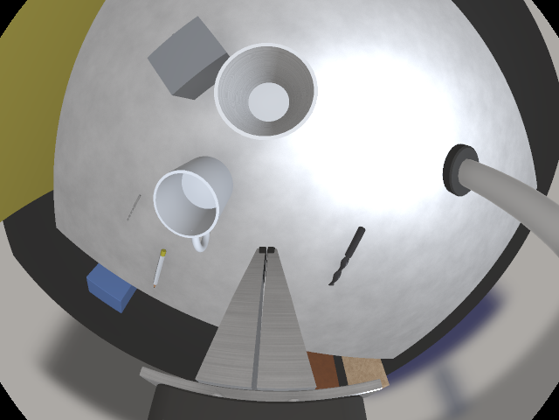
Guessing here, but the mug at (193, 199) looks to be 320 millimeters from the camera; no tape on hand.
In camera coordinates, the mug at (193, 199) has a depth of 263 millimeters.
